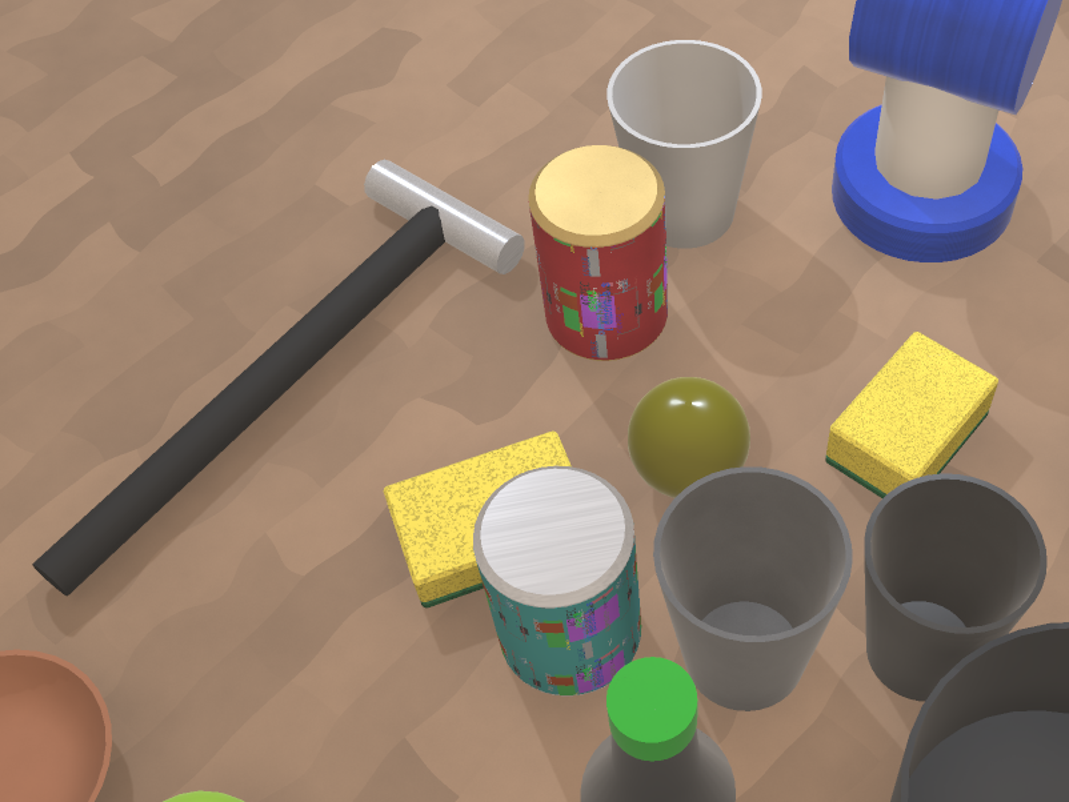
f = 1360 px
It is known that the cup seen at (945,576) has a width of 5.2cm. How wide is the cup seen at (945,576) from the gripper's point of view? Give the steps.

Real size = 5.2 cm, as given
Answer: 5.2 cm
